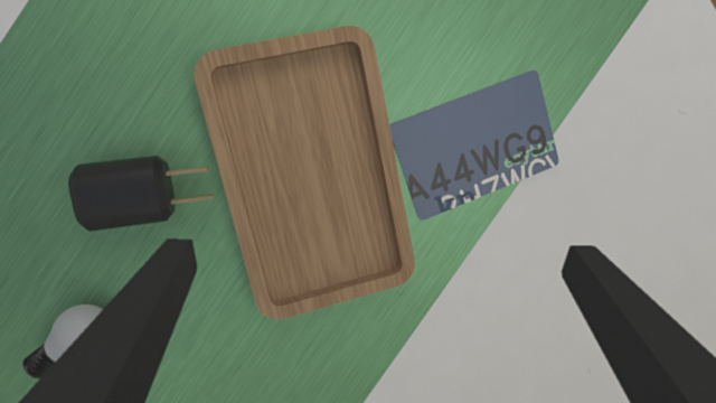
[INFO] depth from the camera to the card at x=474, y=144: 0.25 metres
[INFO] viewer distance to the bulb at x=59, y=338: 0.2 metres
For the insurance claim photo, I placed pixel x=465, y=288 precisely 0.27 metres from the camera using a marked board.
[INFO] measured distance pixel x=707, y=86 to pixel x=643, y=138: 0.05 metres
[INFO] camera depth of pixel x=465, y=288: 0.27 metres
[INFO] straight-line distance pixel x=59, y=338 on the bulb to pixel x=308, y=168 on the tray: 0.13 metres
